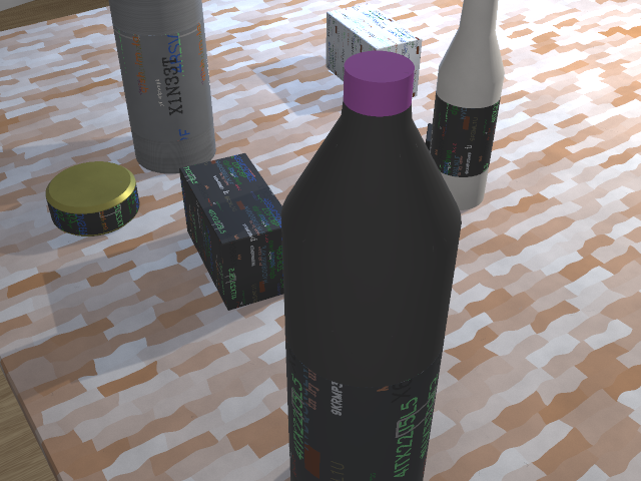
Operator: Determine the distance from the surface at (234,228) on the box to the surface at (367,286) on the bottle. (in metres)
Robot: 0.292 m.
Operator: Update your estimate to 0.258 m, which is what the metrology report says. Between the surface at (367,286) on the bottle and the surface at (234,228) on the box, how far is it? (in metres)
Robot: 0.258 m.
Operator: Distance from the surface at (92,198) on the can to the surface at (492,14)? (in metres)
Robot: 0.351 m.
